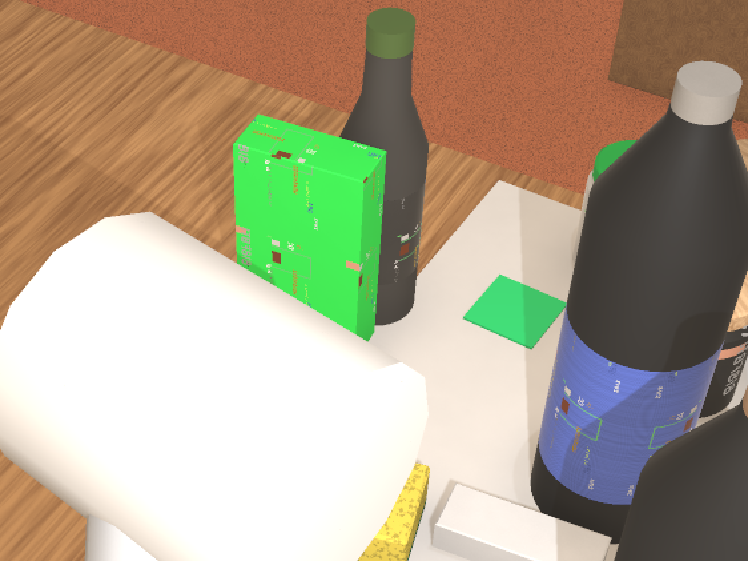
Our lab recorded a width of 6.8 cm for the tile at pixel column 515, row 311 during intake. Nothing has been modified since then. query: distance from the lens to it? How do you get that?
Real size = 6.8 cm, as given
Edge pixels: (481, 296), (548, 326)
Size in the image = √((548 - 481)² + (326 - 296)²) = 73 px
Focal length ≈ 1360 px
Depth = focal length · real size / size in the image = 1360 · 6.8 / 73 = 126.7 cm
